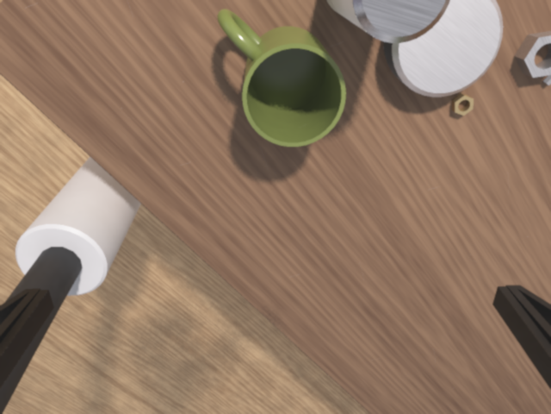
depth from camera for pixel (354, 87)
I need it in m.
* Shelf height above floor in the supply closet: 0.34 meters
0.381 meters.
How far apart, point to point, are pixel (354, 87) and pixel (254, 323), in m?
1.069 meters.
